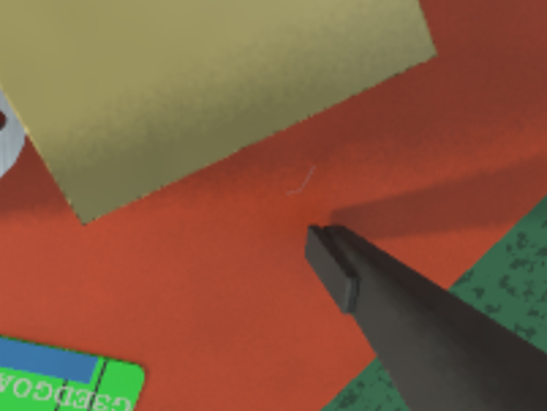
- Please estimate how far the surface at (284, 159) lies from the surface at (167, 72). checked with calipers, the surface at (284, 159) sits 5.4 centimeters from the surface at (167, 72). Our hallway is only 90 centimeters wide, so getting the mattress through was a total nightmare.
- 5.4 centimeters
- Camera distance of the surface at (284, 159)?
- 12.5 centimeters
